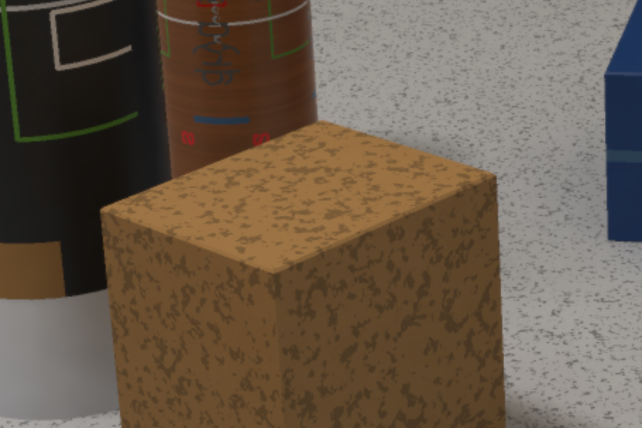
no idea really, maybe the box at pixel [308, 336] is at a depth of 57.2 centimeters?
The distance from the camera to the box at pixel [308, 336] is 74.8 centimeters.
